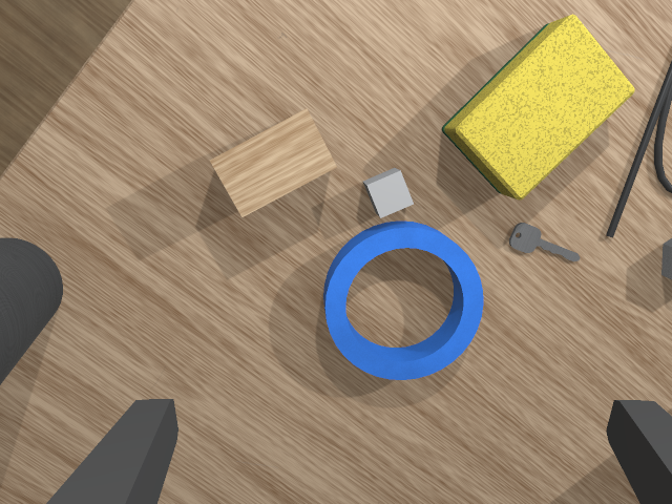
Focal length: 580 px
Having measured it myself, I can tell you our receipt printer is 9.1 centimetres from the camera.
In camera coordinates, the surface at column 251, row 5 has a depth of 34.9 centimetres.
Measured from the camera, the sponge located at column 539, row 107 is 33.8 centimetres away.
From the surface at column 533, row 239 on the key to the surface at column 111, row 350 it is 29.2 centimetres.
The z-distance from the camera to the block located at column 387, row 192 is 35.7 centimetres.
